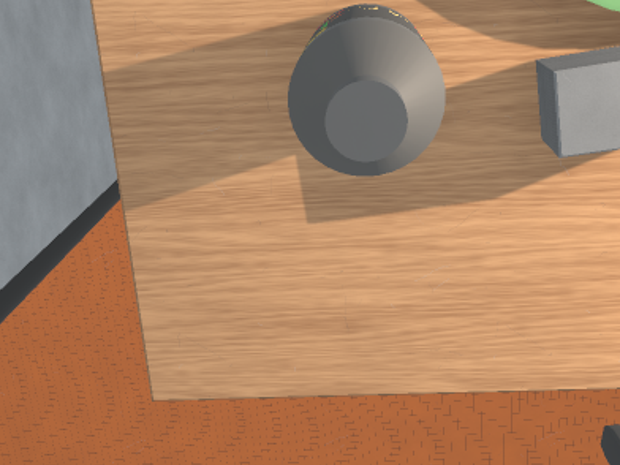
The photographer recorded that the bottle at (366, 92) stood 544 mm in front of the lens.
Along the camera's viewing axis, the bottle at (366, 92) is 544 mm out.
